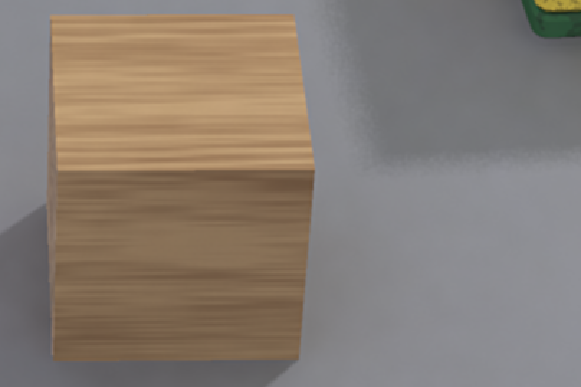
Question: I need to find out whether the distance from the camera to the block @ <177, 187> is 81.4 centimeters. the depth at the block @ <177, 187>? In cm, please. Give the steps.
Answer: True size ≈ 4.6 cm
Edge pixels: (48, 187), (312, 187)
Size in the image = 312 − 48 = 264 px
Focal length ≈ 3430 px
Depth = focal length × true size ÷ size in the image = 3430 × 4.6 ÷ 264 = 59.8 cm
